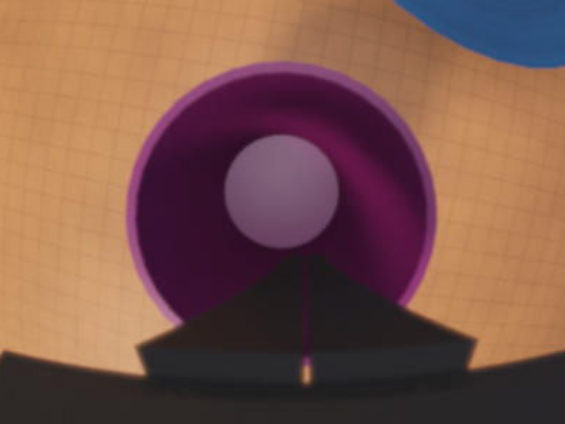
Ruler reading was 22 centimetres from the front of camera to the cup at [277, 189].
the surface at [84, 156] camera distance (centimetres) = 22.1
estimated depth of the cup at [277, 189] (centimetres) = 22
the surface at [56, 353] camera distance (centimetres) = 24.2
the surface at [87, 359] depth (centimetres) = 24.2
